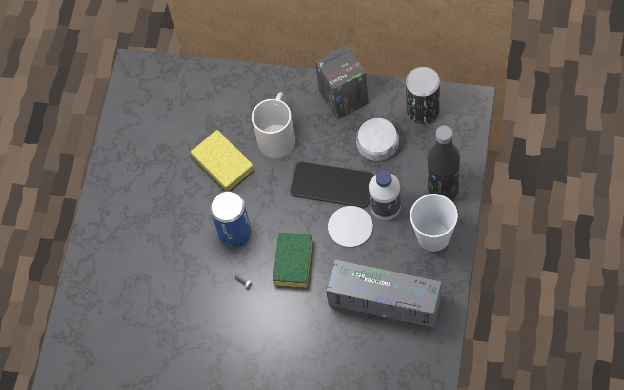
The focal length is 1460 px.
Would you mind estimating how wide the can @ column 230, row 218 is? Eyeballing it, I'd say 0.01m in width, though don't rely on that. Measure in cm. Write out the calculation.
Distance ≈ 277.0 cm
Edge pixels: (214, 224), (247, 213)
Apparent span = √((247 − 214)² + (224 − 213)²) = 35 px
True span = distance × apparent span ÷ focal length = 277.0 × 35 ÷ 1460 = 6.6 cm
